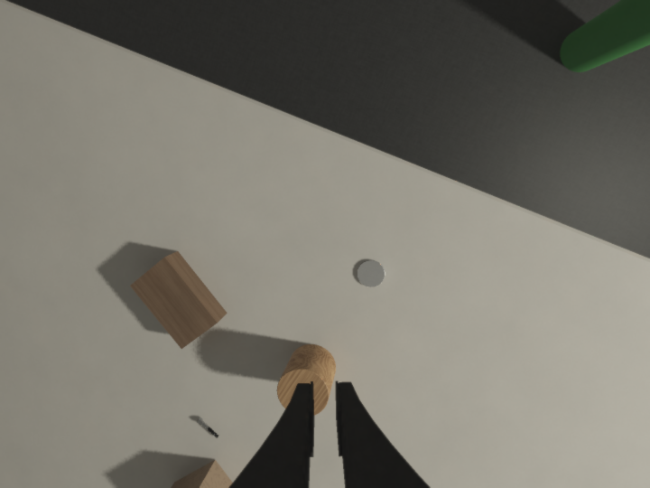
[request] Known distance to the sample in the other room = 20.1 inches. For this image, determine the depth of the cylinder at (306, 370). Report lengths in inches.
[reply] 11
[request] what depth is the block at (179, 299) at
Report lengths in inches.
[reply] 12
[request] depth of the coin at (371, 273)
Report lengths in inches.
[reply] 11.7
